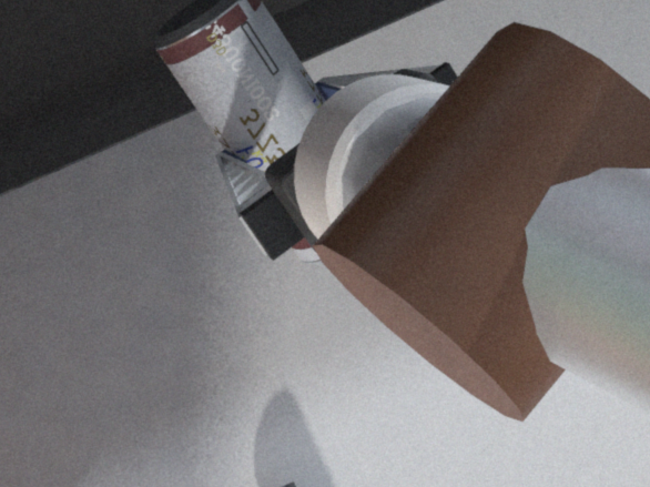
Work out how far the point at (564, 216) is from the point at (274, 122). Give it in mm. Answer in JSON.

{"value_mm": 286}

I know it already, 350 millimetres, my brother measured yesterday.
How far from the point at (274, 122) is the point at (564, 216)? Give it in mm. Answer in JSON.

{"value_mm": 350}

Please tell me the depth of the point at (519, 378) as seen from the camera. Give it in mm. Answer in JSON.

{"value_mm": 539}

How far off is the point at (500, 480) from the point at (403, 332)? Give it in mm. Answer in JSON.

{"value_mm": 447}

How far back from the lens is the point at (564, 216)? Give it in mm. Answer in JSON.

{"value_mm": 524}

